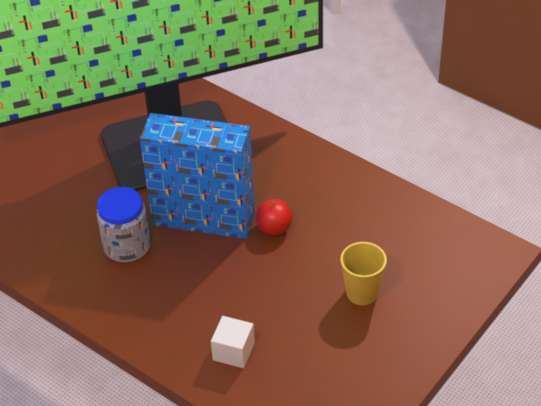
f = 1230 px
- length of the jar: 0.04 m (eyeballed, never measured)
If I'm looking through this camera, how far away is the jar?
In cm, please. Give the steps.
Real span ≈ 12.1 cm
Opposite edges: (116, 188), (130, 261)
Apparent span = √((130 - 116)² + (261 - 188)²) = 74 px
Distance = focal length × real span / apparent span = 1230 × 12.1 / 74 = 201.1 cm
